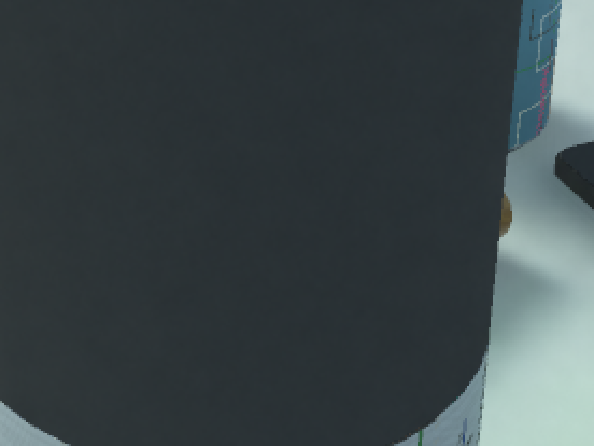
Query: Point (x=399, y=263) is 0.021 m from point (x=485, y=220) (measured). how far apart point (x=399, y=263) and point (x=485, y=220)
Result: You said it's 0.021 m.
